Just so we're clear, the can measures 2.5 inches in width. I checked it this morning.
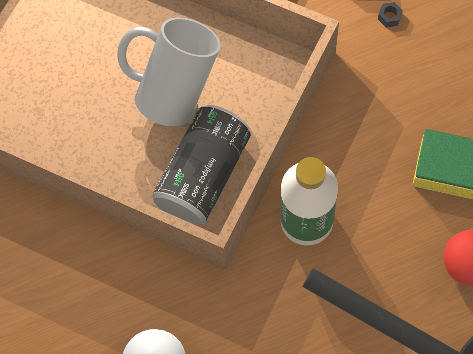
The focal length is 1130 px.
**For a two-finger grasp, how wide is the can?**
2.5 inches

